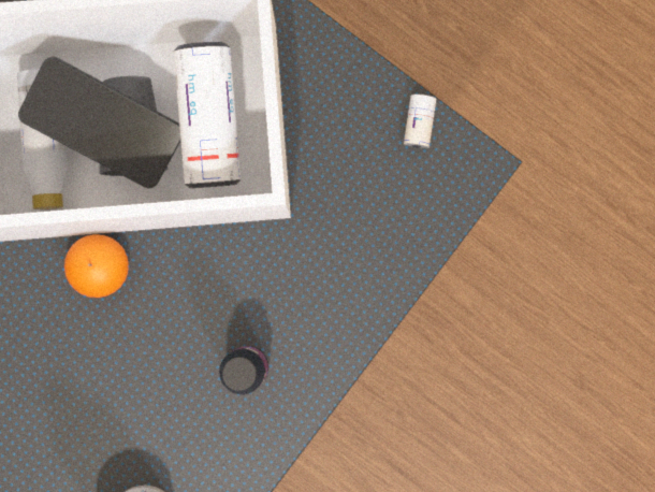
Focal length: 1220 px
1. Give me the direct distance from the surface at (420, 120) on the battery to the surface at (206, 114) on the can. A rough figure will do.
23 cm
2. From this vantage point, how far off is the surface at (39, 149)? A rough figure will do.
120 cm
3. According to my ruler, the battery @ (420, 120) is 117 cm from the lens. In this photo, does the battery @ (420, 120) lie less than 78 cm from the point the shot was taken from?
No
